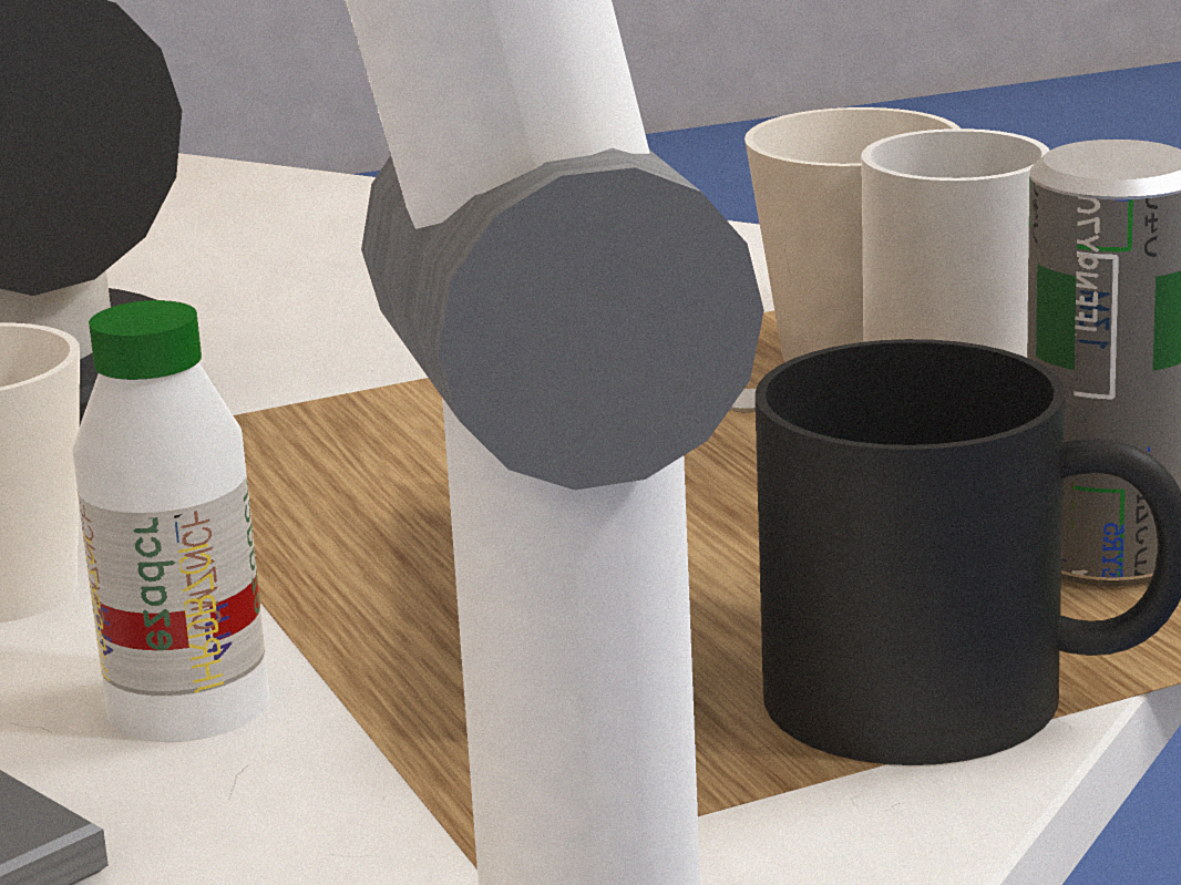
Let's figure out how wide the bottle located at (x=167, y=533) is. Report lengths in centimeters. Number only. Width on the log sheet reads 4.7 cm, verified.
4.7

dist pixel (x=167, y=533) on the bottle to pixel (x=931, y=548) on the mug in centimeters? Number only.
21.3

